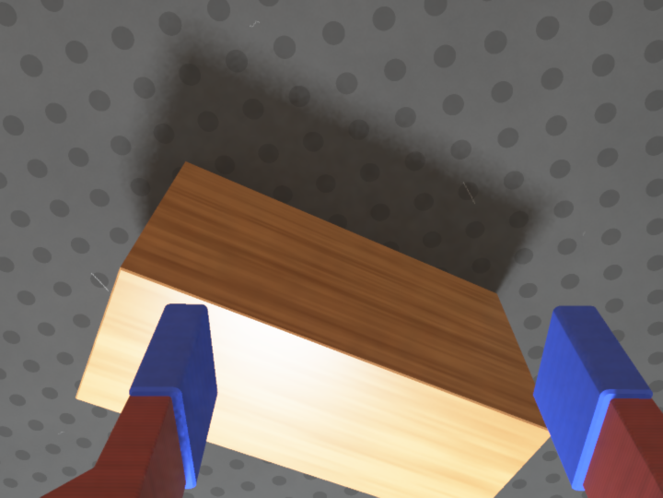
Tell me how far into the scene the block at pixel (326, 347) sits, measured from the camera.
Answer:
6.8 inches
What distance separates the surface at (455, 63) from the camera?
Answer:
8.3 inches
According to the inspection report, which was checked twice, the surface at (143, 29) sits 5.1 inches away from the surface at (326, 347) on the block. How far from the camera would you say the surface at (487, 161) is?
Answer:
9.1 inches
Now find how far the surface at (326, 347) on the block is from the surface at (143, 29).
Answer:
5.1 inches
